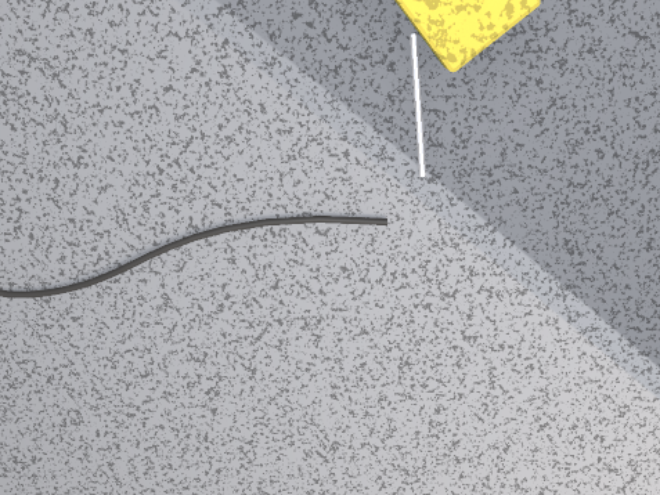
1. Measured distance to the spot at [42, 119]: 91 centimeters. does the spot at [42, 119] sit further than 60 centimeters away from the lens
yes
